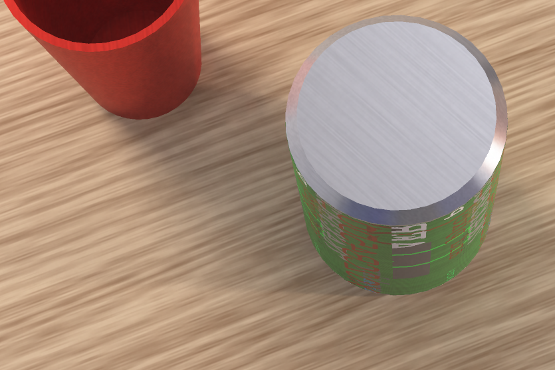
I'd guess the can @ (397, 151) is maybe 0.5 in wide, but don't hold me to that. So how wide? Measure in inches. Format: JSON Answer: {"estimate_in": 2.8}
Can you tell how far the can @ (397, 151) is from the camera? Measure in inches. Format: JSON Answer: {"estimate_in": 20.6}
